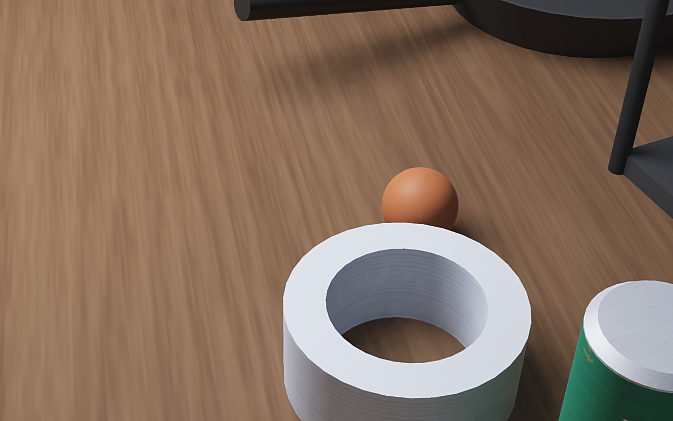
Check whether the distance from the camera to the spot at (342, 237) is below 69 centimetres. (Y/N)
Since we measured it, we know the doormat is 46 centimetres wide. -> Y
